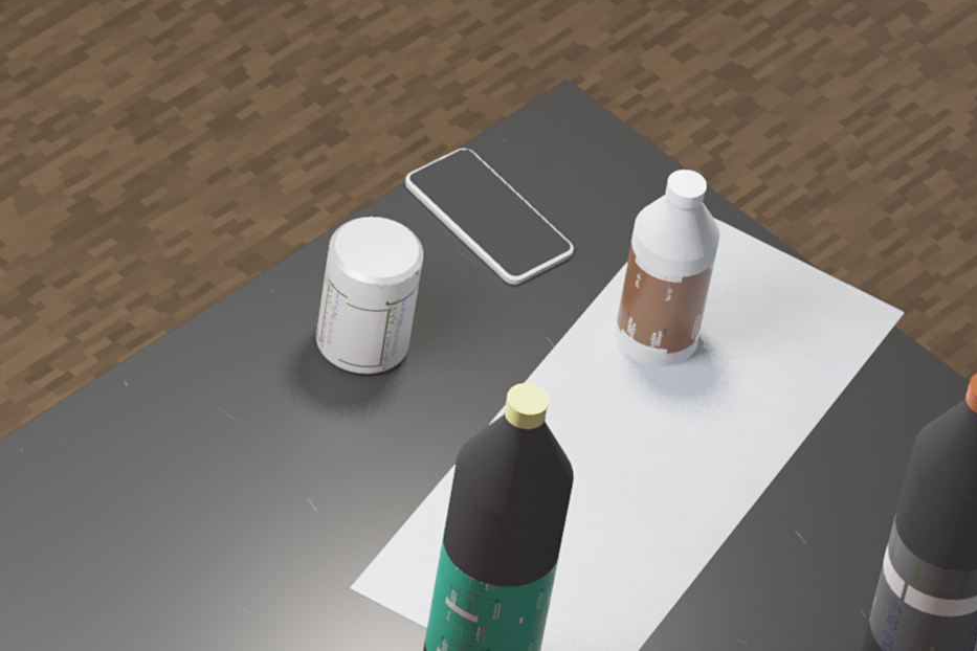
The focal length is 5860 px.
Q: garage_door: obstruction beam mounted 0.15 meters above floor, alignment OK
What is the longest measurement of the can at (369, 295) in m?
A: 0.13
